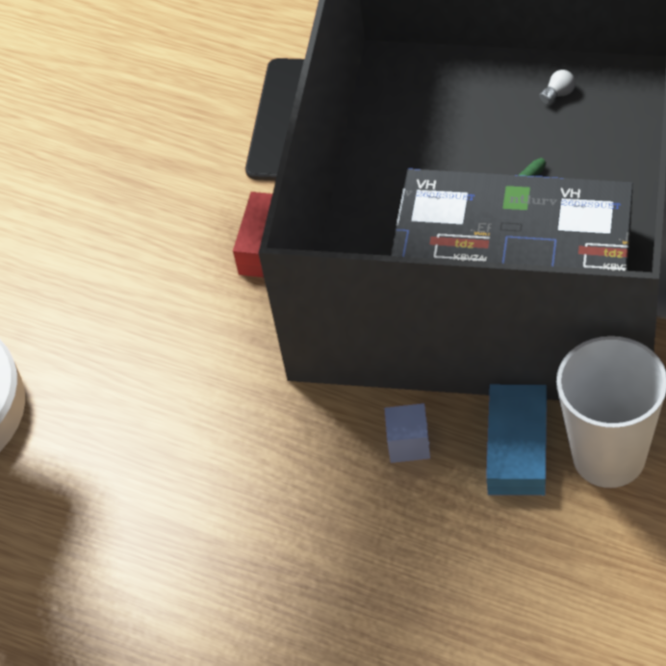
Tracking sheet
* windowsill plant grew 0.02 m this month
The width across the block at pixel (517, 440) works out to 0.04 m.
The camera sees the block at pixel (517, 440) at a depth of 1.39 m.
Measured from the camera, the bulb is 1.62 m away.
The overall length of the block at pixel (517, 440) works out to 0.09 m.
